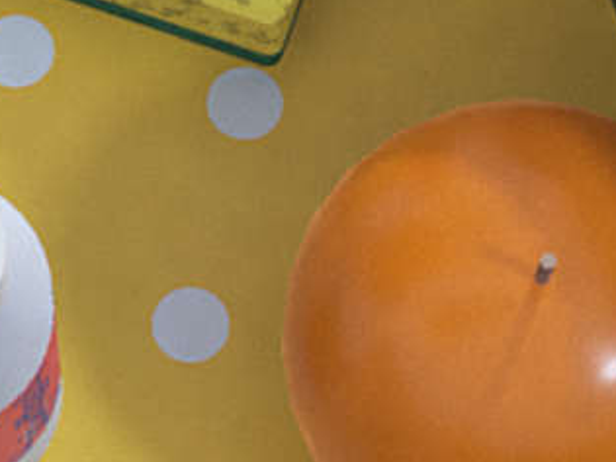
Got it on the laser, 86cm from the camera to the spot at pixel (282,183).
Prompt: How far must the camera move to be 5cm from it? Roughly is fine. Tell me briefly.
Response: That would be 81cm.

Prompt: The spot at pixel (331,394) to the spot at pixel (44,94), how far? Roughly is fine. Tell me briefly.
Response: I get 14cm.

